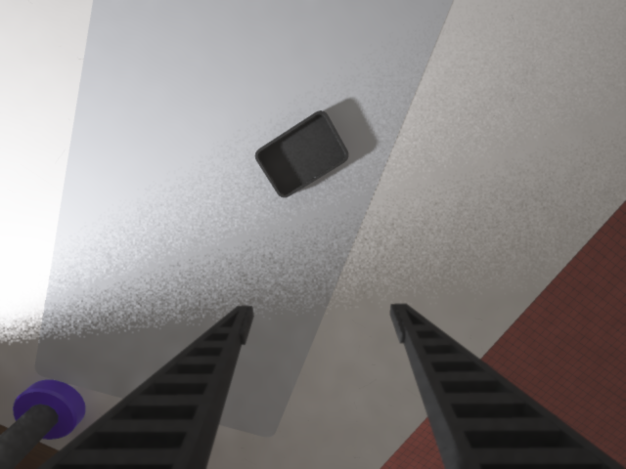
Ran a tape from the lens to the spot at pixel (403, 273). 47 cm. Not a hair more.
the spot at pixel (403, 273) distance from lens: 47 cm
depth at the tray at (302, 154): 42 cm
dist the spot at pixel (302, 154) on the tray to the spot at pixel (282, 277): 19 cm
